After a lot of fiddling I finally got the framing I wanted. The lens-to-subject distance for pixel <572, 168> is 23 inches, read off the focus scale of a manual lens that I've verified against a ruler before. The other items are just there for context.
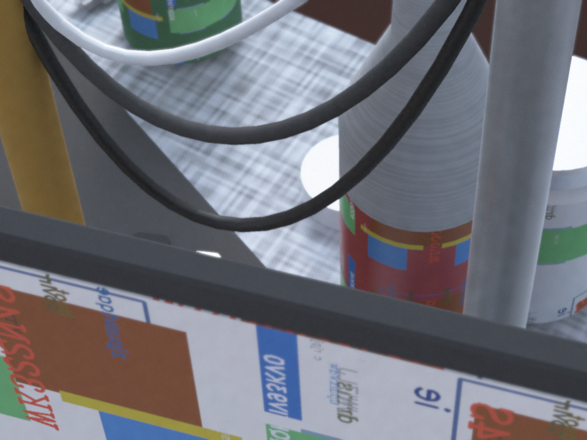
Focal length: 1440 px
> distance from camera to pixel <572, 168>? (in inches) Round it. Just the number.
23
